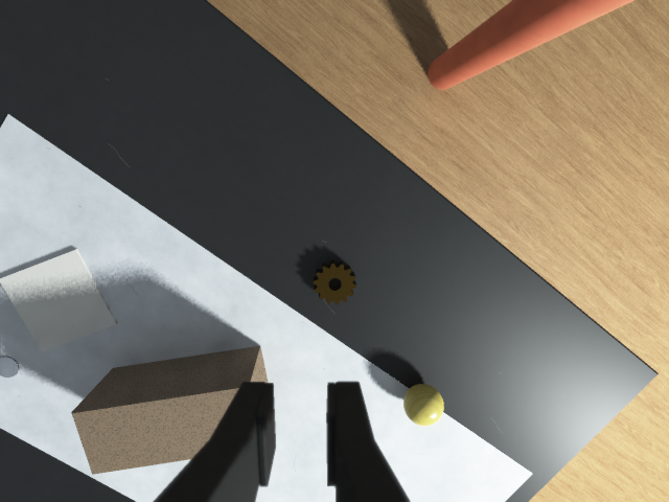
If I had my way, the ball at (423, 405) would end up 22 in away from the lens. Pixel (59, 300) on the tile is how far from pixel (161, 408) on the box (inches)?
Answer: 6
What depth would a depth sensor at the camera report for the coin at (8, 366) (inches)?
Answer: 17
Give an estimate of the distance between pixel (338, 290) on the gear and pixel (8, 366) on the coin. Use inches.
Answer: 14
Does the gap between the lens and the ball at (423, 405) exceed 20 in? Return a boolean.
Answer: False
